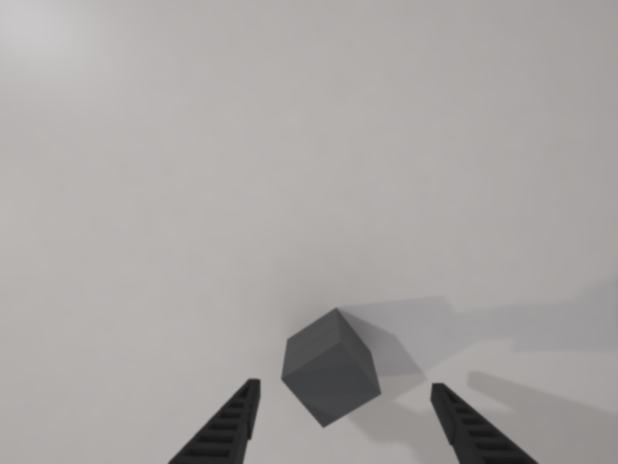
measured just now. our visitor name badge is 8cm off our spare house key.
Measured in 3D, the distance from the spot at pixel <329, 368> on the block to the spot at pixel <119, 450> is 15.1cm.
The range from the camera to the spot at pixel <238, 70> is 15cm.
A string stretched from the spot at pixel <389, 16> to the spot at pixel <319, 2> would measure 3cm.
